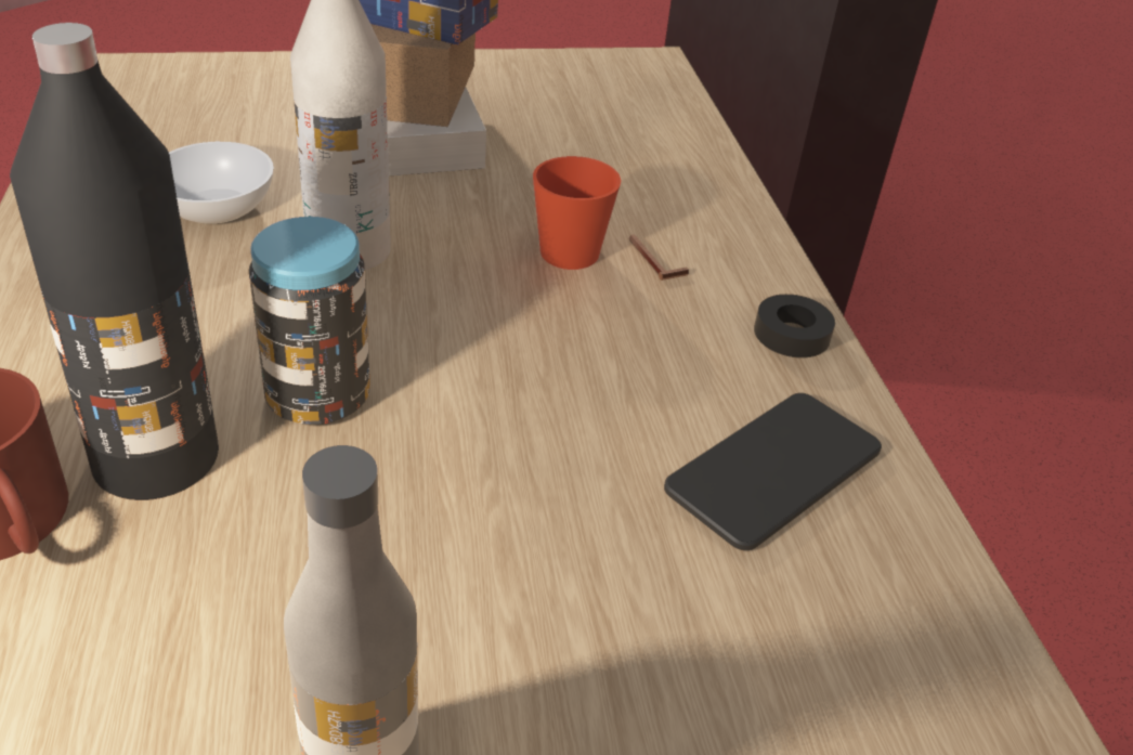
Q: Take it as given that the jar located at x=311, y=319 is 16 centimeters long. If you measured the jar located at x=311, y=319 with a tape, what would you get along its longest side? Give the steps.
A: True size ≈ 16.0 cm (your figure)
So the length is 16.0 cm.
